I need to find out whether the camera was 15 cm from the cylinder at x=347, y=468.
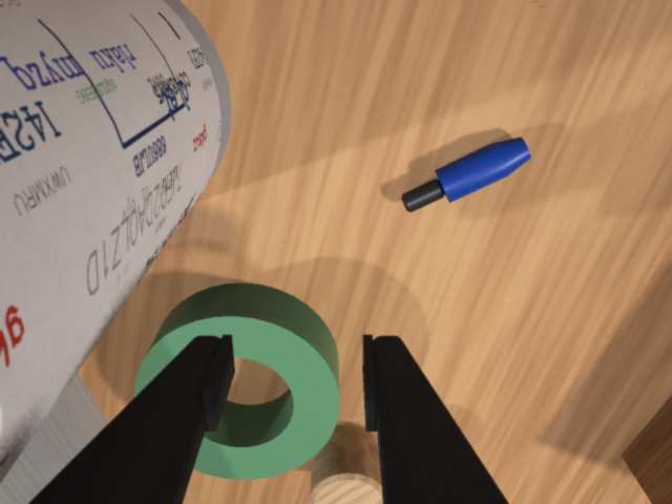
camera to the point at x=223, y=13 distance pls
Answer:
roughly 13.2 cm
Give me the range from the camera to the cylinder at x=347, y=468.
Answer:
roughly 16.5 cm
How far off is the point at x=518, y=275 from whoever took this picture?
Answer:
roughly 16.1 cm
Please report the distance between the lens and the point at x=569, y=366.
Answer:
roughly 17.5 cm
